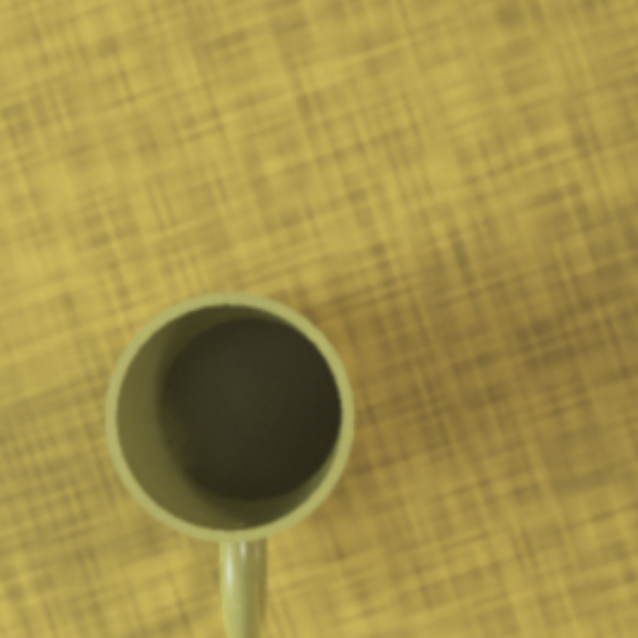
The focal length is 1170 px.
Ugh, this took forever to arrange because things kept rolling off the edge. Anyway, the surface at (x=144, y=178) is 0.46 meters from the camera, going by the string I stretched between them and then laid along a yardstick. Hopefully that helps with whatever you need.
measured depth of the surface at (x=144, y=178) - 0.46 meters
